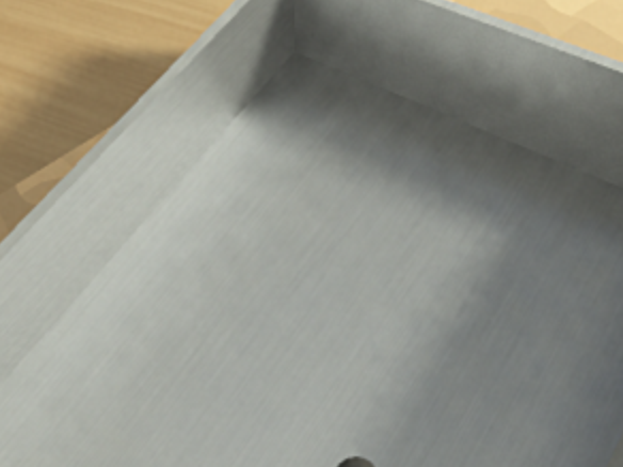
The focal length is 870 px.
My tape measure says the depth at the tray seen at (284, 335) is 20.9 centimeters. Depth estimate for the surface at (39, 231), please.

18.5 centimeters

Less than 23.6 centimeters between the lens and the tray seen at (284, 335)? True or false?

True

